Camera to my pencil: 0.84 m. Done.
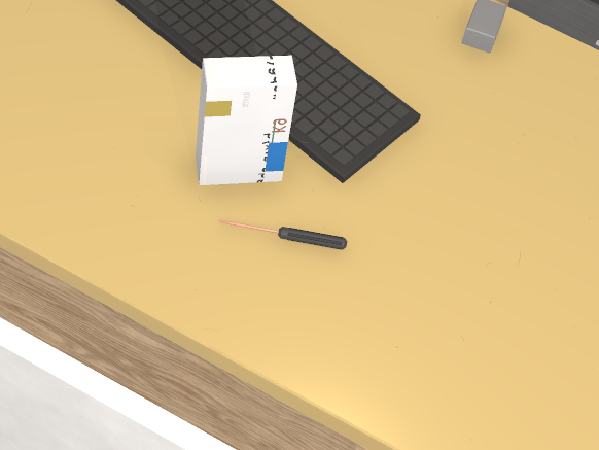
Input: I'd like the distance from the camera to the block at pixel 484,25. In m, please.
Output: about 1.57 m
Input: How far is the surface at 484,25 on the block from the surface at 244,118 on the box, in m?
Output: about 0.37 m
